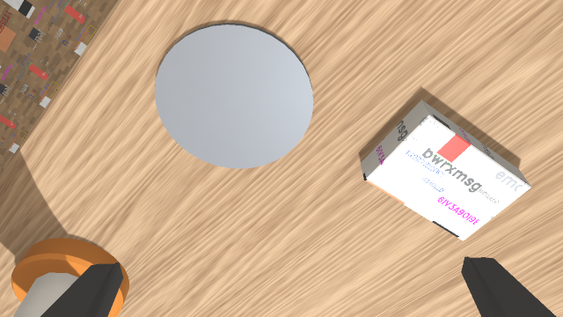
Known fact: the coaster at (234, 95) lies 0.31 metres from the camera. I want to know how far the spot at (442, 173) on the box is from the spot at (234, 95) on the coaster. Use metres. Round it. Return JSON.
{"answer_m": 0.15}

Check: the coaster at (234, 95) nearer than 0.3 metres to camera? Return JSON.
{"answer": false}

